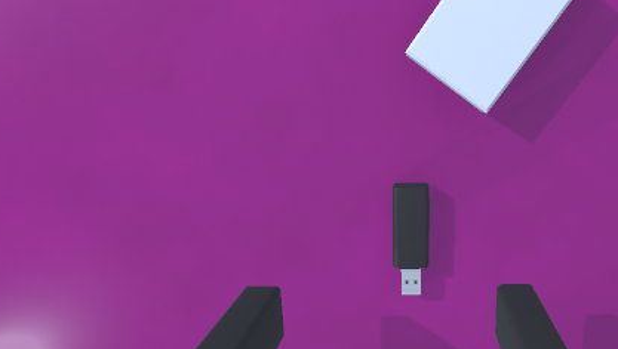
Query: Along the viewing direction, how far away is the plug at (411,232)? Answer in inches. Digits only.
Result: 7
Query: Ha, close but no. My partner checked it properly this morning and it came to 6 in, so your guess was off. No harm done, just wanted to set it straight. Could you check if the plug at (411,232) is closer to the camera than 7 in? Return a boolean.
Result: True
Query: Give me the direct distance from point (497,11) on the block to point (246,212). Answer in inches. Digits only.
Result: 4
